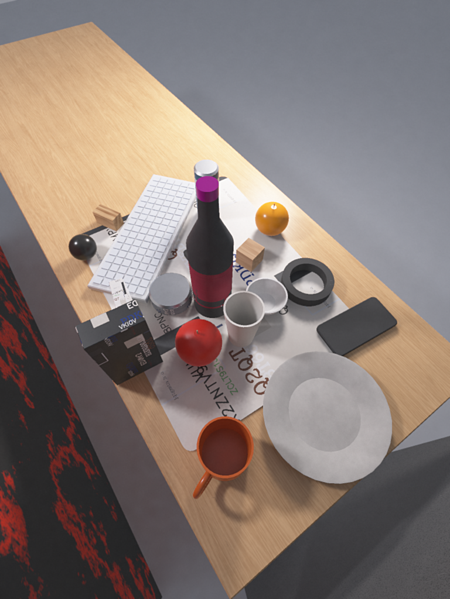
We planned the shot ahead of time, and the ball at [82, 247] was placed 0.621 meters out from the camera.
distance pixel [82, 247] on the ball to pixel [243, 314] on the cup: 0.323 meters
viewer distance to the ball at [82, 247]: 0.621 meters
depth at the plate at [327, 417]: 0.509 meters
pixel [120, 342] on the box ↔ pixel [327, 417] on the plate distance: 0.323 meters
